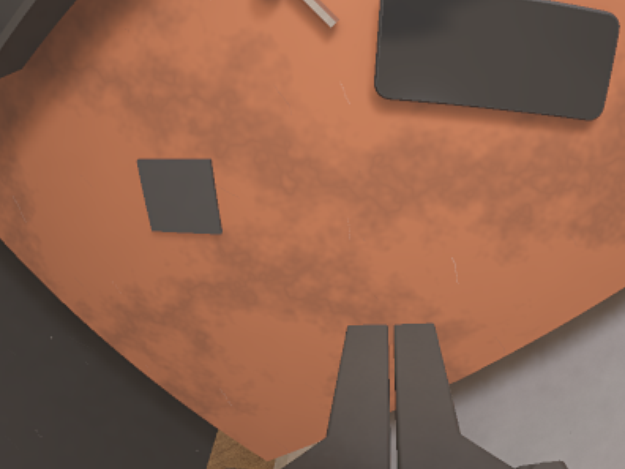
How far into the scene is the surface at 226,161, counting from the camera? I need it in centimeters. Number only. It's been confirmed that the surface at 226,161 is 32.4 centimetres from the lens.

32.4

